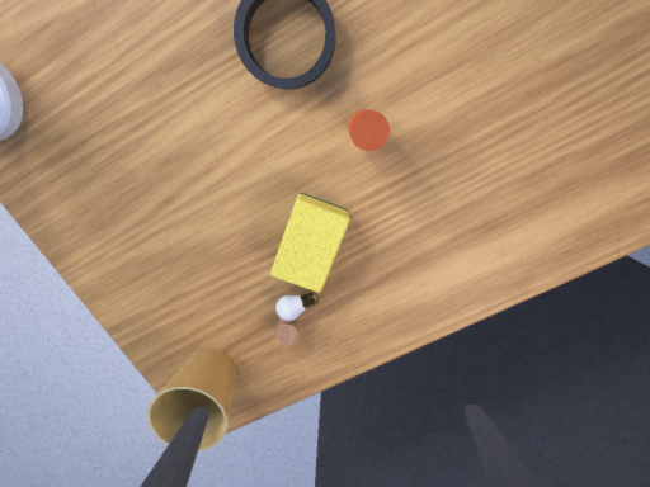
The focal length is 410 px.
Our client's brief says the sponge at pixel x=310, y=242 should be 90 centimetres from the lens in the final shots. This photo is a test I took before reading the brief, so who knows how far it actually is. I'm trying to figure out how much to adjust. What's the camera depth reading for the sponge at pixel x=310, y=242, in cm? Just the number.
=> 43
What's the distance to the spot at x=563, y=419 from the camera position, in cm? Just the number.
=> 68
